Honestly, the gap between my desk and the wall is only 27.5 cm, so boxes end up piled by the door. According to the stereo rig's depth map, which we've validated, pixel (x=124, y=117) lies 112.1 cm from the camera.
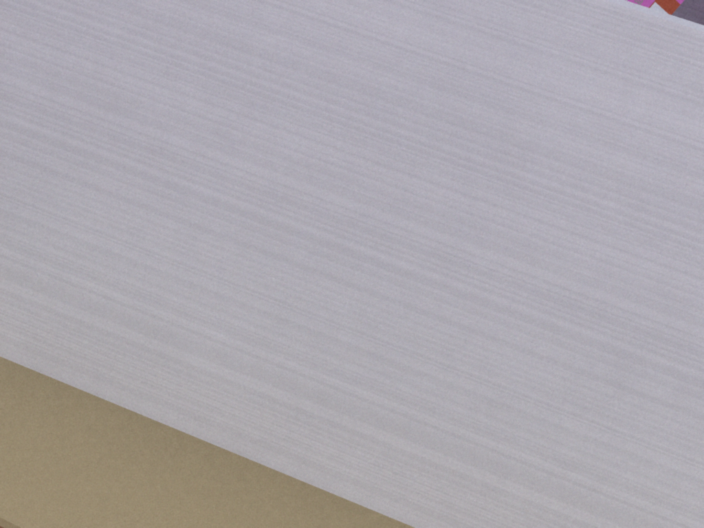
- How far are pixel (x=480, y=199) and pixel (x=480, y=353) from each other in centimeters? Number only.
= 6.8
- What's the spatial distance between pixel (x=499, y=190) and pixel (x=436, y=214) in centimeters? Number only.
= 3.2
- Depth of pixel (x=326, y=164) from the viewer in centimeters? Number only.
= 108.2
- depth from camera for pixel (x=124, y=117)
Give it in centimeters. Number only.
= 112.1
